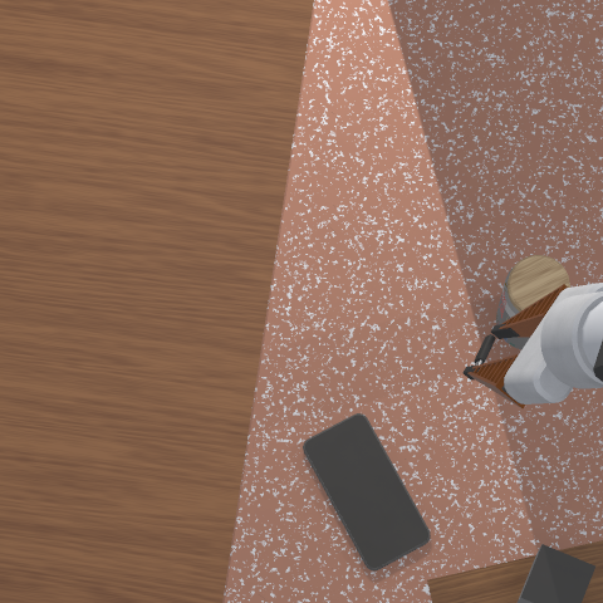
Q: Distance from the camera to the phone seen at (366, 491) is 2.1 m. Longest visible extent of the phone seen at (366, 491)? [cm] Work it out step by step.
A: Distance = 210.0 cm, as given
Edges: (331, 427), (401, 555)
Size in the image = √((401 − 331)² + (555 − 427)²) = 146 px
Focal length ≈ 2150 px
Physical size = distance × size in the image ÷ focal length = 210.0 × 146 ÷ 2150 = 14.3 cm
